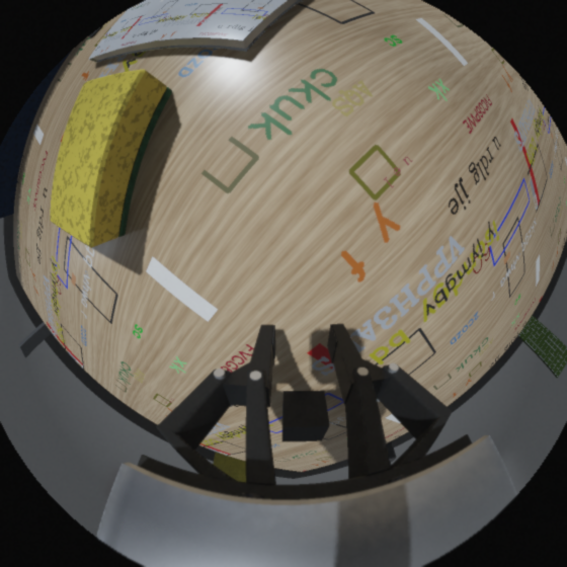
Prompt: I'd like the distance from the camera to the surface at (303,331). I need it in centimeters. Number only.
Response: 12.8

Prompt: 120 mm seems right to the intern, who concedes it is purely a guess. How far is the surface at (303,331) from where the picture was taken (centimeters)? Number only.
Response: 12.8

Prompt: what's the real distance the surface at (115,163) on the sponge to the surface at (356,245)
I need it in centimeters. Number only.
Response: 14.2

